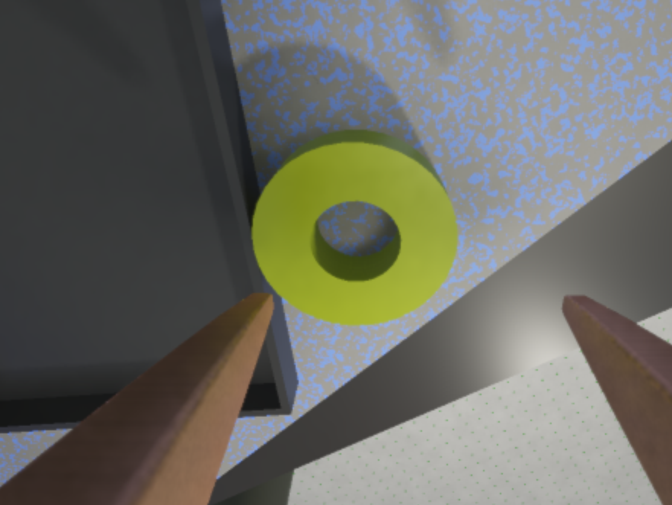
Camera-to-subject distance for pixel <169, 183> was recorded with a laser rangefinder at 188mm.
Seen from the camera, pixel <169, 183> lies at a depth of 188mm.
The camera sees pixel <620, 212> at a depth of 178mm.
